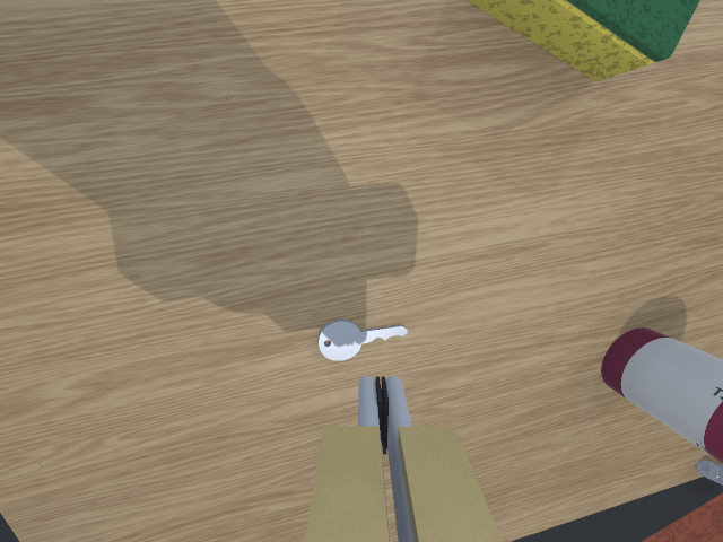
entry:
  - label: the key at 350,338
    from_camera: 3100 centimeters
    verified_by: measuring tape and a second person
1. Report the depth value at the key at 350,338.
That 3100 centimeters doesn't fit this picture. I'd estimate 18.1 centimeters.
